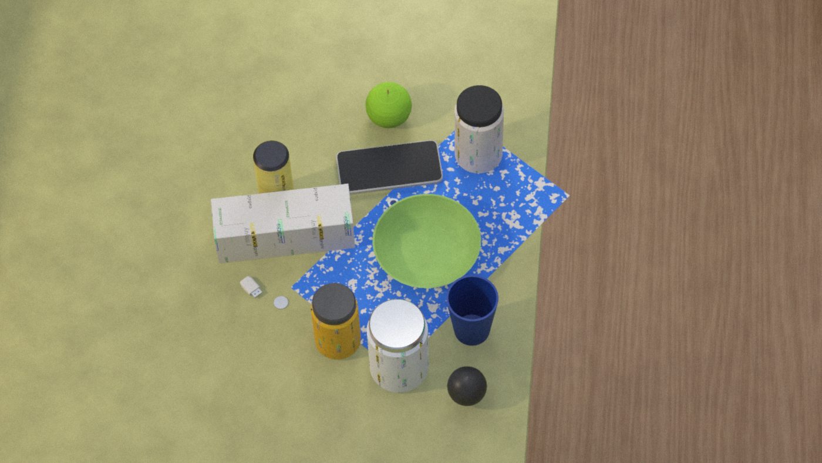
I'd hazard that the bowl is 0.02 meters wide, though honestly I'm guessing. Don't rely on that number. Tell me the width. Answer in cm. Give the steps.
Depth: about 308.9 cm
Opposite edges: (372, 240), (480, 240)
Size in the image = 480 - 372 = 108 px
Focal length: about 2080 px
Actual size = depth * size in the image / focal length = 308.9 * 108 / 2080 = 16.0 cm
